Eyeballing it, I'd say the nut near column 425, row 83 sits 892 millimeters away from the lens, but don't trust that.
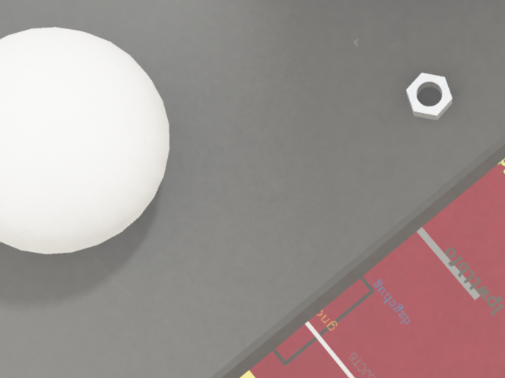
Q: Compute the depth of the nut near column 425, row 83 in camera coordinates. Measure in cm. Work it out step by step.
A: Real size ~ 1.3 cm
Edge pixels: (410, 103), (449, 89)
Size in the image = sqrt((449 - 410)**2 + (103 - 89)**2) = 41 px
Focal length ~ 1430 px
Depth = focal length * real size / size in the image = 1430 * 1.3 / 41 = 45.3 cm
